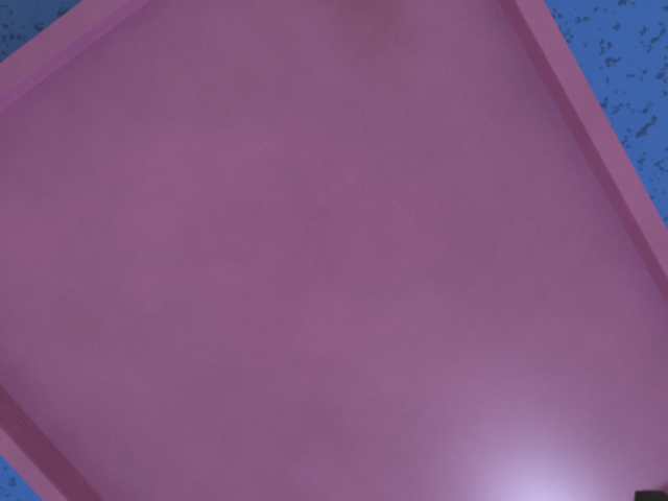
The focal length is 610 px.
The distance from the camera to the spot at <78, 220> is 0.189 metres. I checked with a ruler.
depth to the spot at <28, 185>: 0.186 metres
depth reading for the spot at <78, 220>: 0.189 metres
